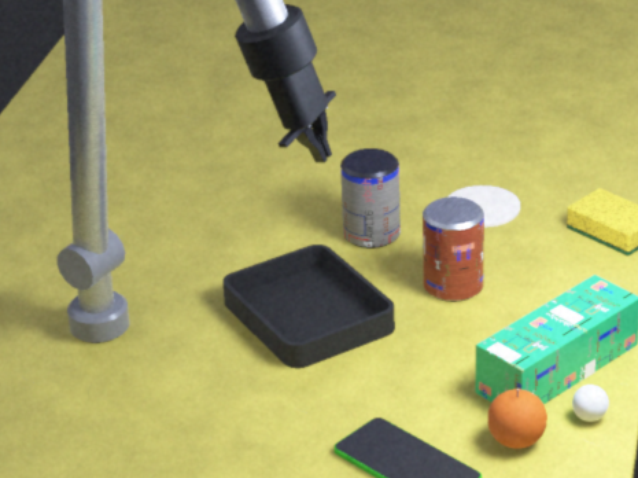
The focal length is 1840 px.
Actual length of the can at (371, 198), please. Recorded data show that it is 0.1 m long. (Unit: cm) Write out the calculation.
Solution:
True size = 10.0 cm (as stated)
No estimate is needed, so the answer is 10.0 cm.
